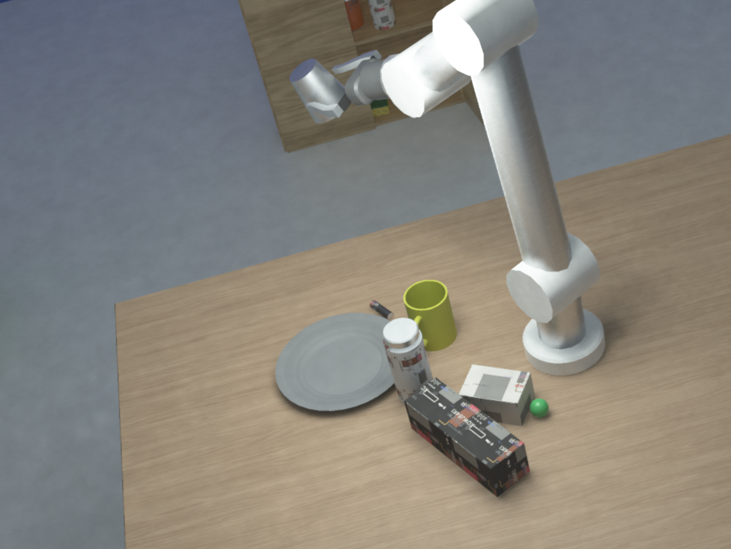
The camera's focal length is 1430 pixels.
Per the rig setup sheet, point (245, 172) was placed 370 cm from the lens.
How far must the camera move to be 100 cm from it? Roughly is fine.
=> 270 cm.
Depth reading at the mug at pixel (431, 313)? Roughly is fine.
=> 197 cm.
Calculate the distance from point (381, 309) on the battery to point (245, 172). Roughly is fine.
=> 168 cm.
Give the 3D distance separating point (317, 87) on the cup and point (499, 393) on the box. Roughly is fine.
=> 53 cm.
